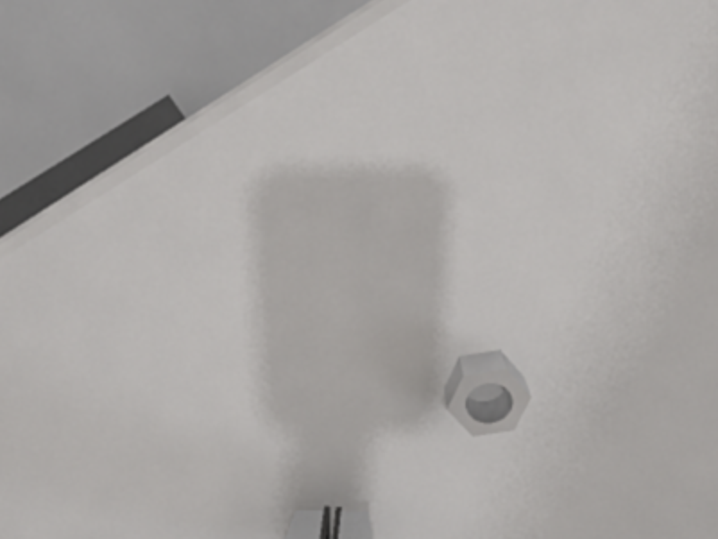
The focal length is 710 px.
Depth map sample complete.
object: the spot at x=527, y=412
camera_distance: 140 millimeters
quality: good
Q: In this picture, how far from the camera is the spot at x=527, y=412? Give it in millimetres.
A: 140
